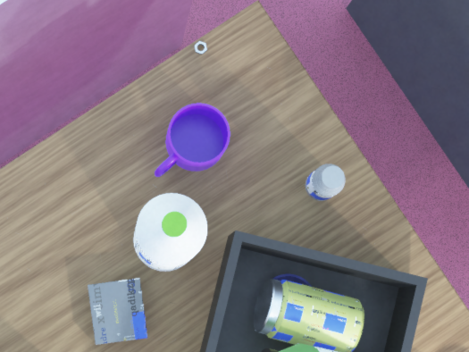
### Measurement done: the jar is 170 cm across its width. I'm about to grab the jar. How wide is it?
About 7 cm, going by the photo. Is 170 cm a typo?

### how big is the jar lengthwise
15 cm

